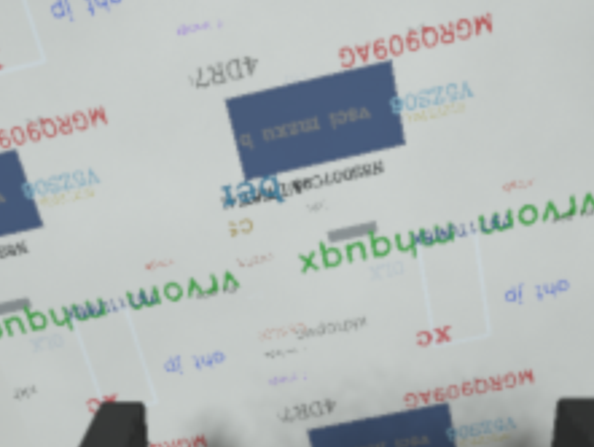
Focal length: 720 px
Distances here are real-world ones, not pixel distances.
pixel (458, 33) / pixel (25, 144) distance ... 112 mm
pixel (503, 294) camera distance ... 199 mm
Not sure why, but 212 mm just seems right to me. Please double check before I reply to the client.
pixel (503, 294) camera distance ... 199 mm
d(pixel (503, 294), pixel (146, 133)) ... 106 mm
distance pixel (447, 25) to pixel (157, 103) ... 74 mm
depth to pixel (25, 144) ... 186 mm
